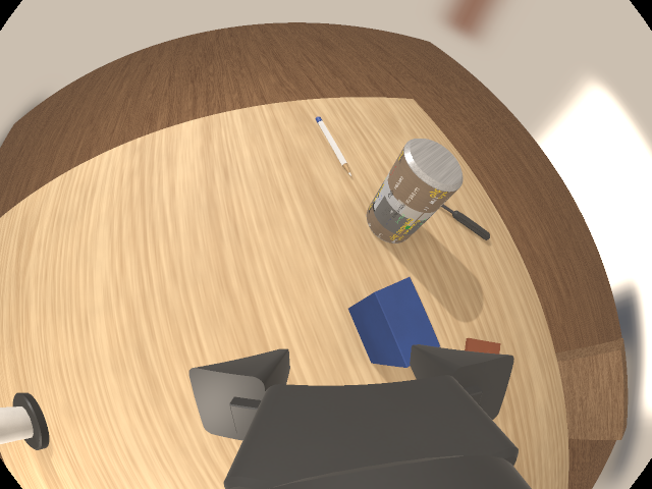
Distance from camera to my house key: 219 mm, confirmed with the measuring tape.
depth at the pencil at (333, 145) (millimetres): 339
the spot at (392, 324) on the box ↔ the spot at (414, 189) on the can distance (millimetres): 118
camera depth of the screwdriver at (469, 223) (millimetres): 323
